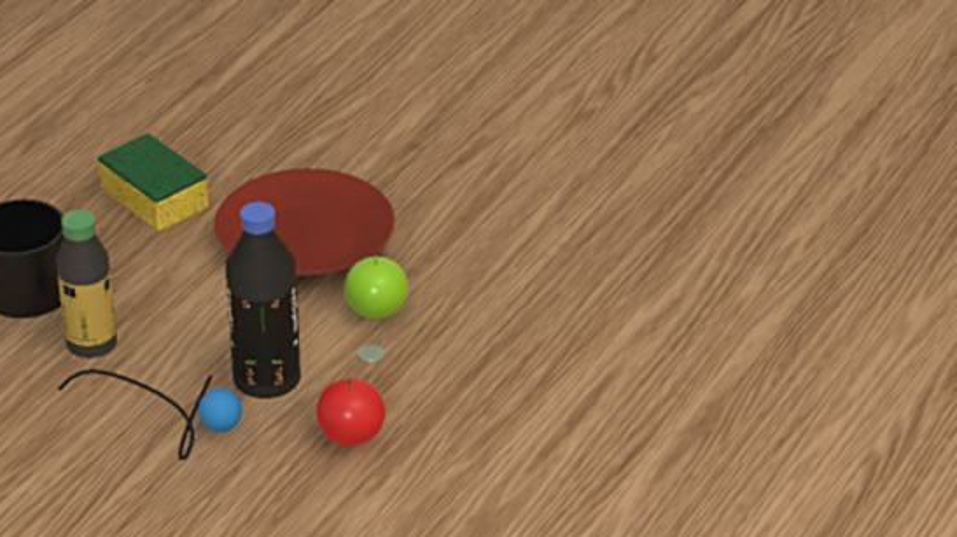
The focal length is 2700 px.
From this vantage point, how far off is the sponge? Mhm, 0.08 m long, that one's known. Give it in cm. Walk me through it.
Real span ≈ 8.0 cm (your figure)
Edge pixels: (111, 150), (196, 212)
Apparent span = √((196 − 111)² + (212 − 150)²) = 105 px
Depth = focal length × real span / apparent span = 2700 × 8.0 / 105 = 205.7 cm
